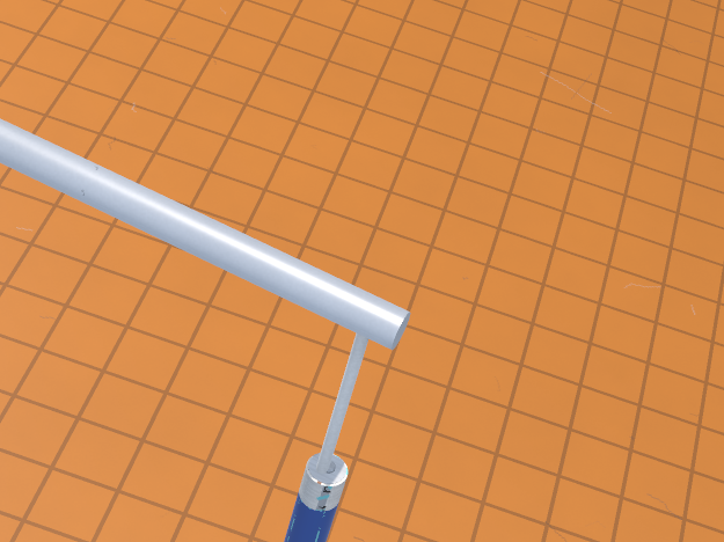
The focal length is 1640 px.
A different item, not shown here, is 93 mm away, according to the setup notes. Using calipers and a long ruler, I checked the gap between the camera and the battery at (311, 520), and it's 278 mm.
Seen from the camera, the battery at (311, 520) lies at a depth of 278 mm.
